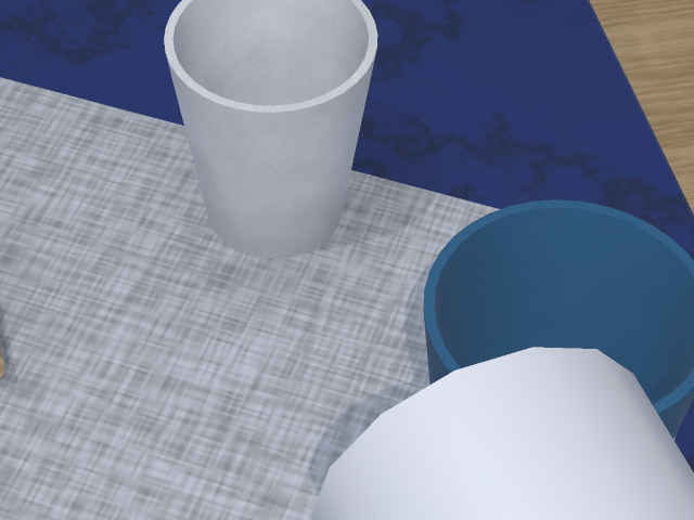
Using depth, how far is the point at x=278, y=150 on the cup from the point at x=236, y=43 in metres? 0.061 m.
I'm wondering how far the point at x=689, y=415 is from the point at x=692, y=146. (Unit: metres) 1.247 m.
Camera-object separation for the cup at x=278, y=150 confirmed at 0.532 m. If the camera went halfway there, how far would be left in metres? 0.266 m.
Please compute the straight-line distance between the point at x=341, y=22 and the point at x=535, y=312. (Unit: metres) 0.127 m.
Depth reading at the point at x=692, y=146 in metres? 1.65 m.
